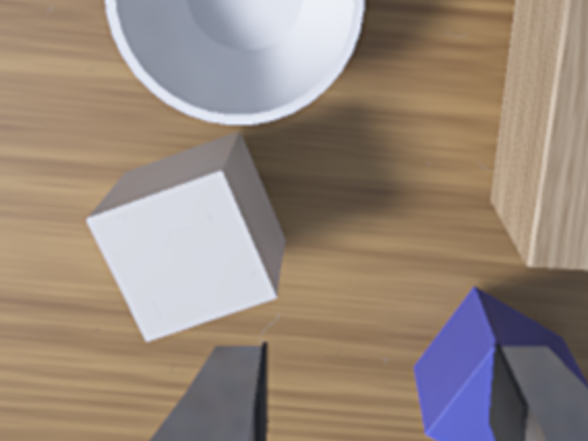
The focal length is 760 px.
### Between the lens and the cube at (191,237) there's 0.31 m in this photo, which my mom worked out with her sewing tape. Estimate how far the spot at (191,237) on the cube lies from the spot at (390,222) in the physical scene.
~0.1 m

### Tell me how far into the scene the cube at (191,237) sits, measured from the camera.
0.31 m

